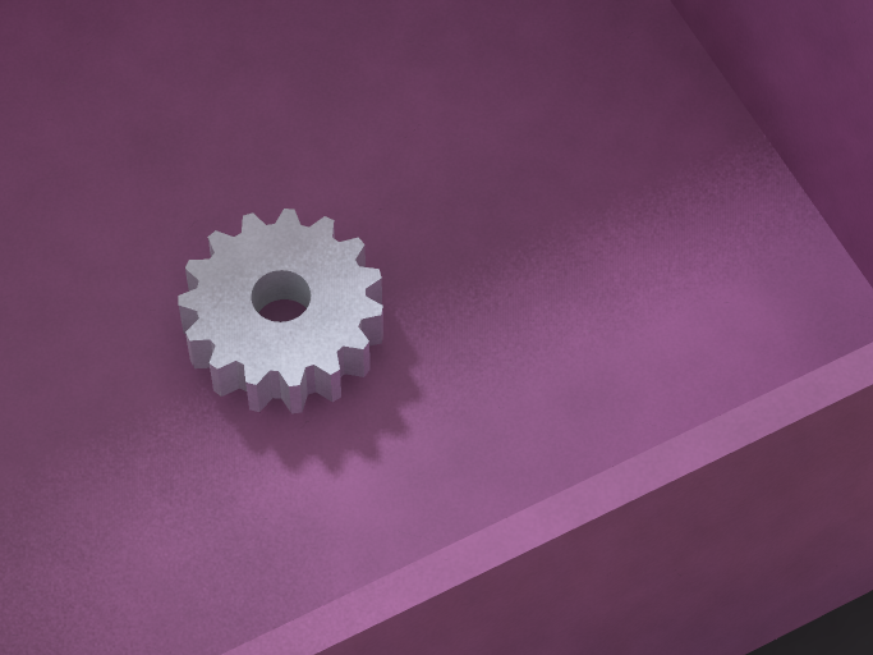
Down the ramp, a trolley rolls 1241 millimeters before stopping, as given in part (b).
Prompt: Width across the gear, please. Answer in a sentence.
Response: The width across the gear works out to 47 millimeters.

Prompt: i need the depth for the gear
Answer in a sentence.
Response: In camera coordinates, the gear has a depth of 531 millimeters.

